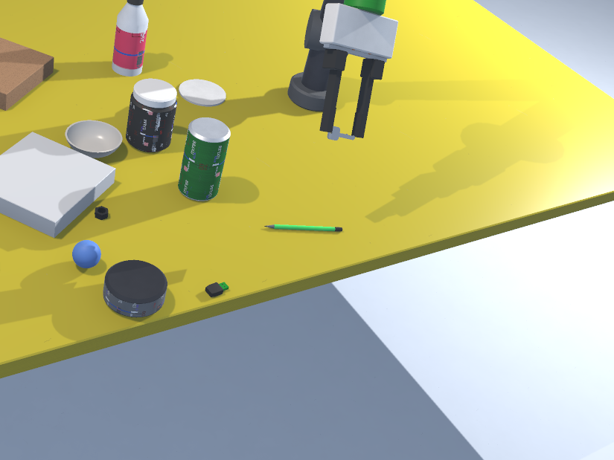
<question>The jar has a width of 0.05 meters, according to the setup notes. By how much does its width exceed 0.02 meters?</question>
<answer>0.03 meters</answer>
